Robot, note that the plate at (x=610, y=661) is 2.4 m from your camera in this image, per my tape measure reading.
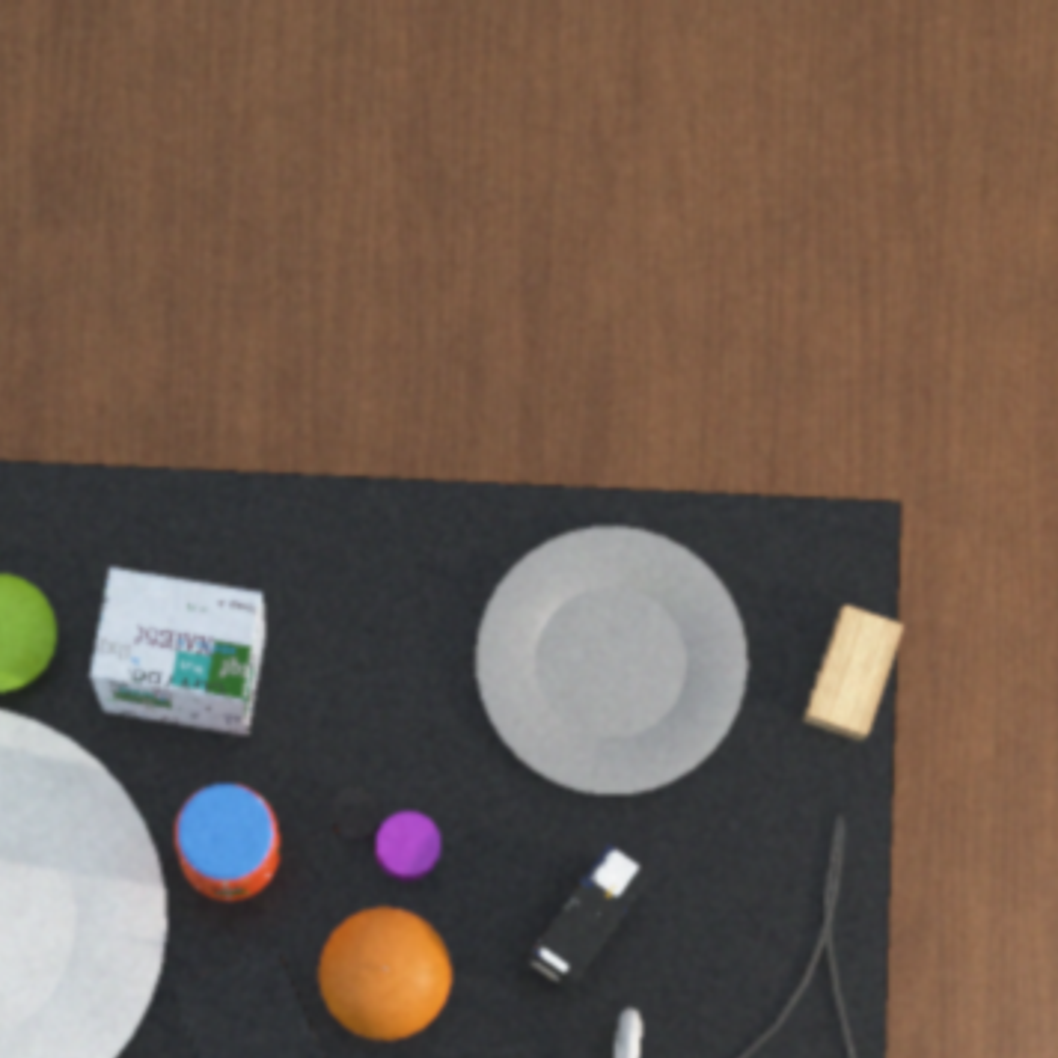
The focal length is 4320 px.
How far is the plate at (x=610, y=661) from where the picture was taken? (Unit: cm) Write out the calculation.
Distance from the camera = 240.0 cm (your figure)
There's nothing to calculate: the depth is 240.0 cm.
